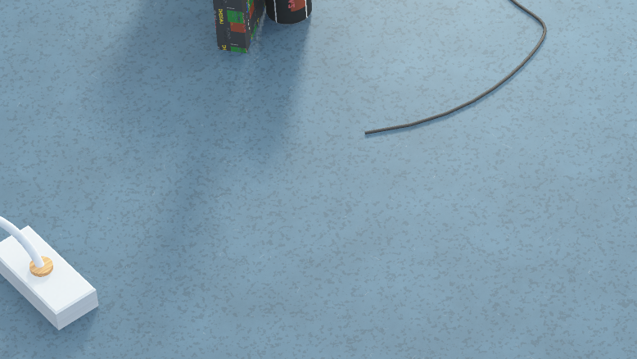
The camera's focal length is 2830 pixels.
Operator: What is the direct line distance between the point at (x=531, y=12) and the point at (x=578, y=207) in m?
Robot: 0.3 m.
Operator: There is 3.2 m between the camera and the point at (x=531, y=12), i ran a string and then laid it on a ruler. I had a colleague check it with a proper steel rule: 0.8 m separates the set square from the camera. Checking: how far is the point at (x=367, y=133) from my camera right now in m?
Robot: 3.1 m.
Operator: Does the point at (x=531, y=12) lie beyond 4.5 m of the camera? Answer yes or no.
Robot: No.
